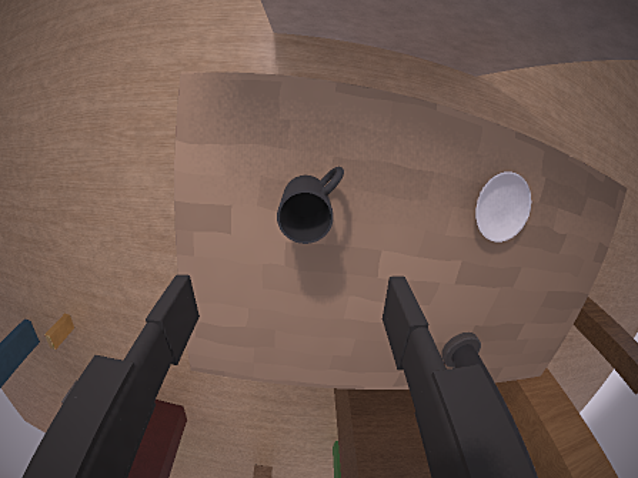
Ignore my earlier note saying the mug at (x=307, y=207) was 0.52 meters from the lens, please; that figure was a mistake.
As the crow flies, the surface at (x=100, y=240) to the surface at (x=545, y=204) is 1.989 meters.
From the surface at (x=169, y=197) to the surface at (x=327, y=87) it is 1.253 meters.
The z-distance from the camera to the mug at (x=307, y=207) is 0.434 meters.
